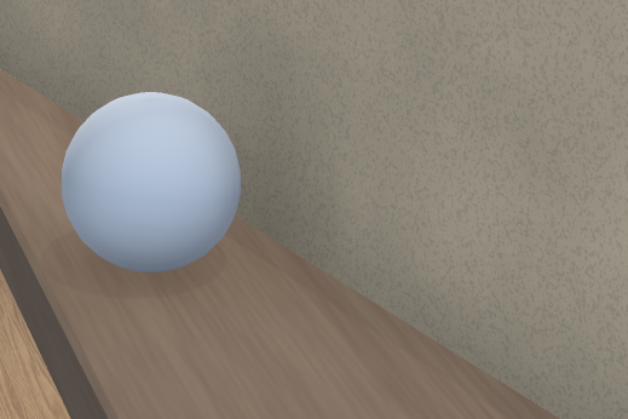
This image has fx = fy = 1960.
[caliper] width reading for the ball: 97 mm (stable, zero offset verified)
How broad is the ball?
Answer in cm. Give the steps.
True size = 9.7 cm (your figure)
Answer: 9.7 cm
